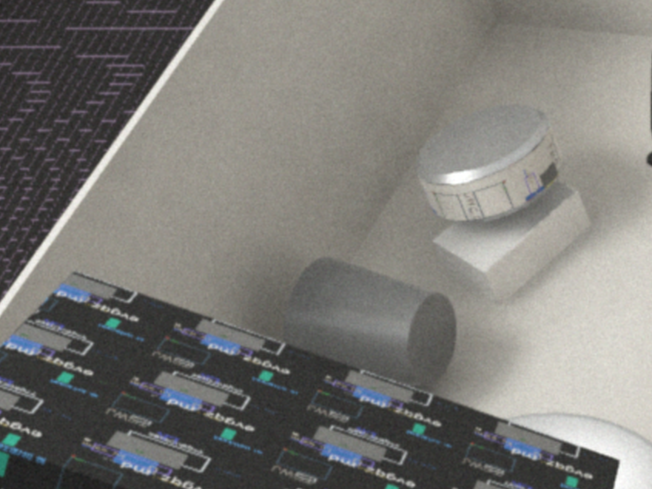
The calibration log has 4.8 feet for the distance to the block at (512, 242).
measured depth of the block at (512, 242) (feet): 4.8
